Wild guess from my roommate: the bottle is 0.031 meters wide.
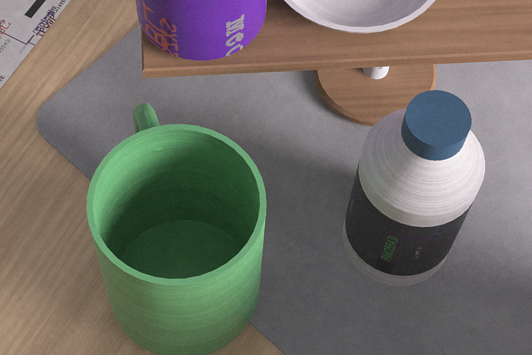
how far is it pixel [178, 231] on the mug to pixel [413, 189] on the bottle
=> 0.151 meters
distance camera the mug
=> 0.577 meters
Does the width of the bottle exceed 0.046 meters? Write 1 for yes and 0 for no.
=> 1
